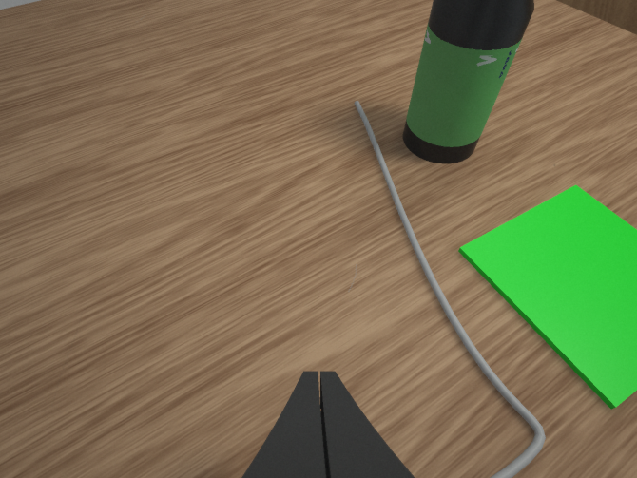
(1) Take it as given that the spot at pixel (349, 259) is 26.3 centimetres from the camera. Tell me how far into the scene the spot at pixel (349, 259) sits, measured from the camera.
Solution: 26.3 centimetres
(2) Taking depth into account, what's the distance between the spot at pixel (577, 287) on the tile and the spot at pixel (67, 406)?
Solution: ~30.3 centimetres
